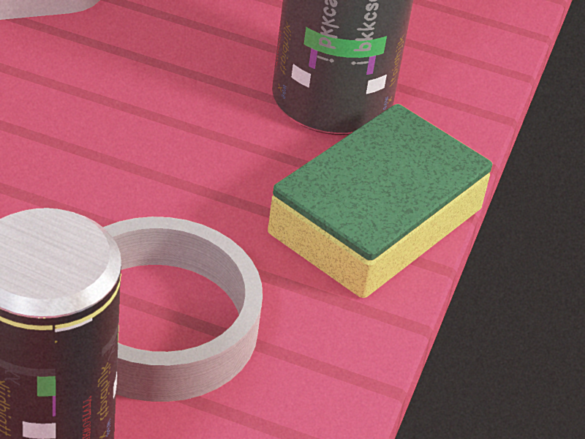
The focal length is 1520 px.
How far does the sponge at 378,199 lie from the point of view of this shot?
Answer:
Roughly 722 millimeters.
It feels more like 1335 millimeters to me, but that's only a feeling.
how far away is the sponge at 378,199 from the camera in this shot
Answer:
Roughly 722 millimeters.
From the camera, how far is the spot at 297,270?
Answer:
Roughly 727 millimeters.
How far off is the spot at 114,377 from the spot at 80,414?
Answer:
Roughly 20 millimeters.
